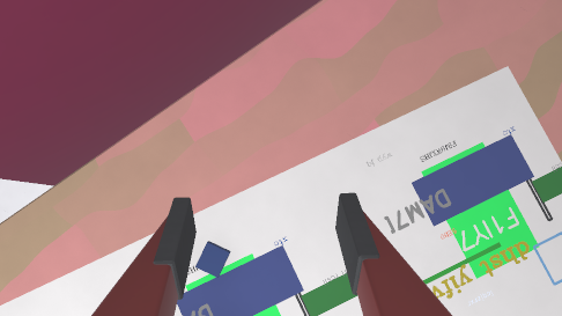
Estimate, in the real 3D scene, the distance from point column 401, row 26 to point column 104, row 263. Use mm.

357

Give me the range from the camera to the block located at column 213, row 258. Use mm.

306

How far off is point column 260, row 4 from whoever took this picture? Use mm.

854

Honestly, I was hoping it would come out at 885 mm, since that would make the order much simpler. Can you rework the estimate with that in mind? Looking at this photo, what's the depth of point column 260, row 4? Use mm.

854

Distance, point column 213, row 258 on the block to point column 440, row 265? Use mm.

204

